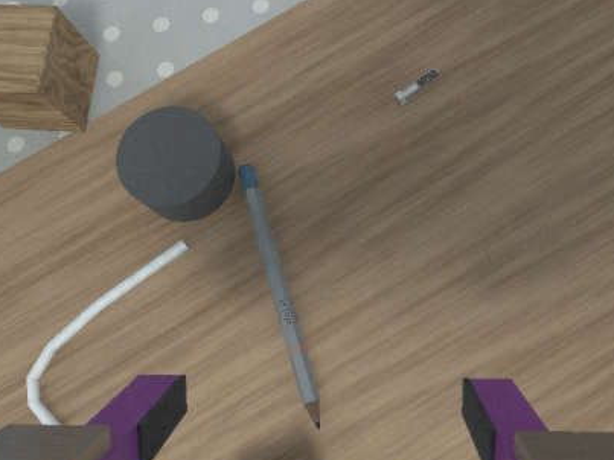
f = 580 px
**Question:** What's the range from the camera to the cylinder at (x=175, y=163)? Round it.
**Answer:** Estimated at 25 centimetres.

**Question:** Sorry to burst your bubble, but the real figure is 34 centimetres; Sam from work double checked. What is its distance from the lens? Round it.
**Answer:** Using the given value, 34 centimetres.

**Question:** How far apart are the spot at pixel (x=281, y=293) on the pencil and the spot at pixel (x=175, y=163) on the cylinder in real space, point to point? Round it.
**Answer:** Straight line: 10 centimetres.

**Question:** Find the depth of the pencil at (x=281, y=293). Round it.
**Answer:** The depth is 34 centimetres.

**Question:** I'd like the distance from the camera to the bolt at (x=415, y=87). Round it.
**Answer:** It's 36 centimetres away.

